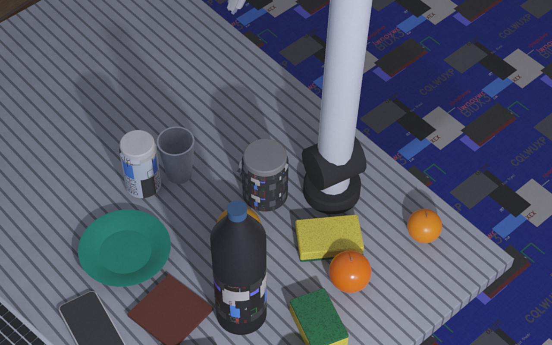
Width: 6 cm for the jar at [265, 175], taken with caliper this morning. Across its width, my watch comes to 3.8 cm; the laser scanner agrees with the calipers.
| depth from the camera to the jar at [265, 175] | 138 cm. |
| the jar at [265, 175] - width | 6 cm. |
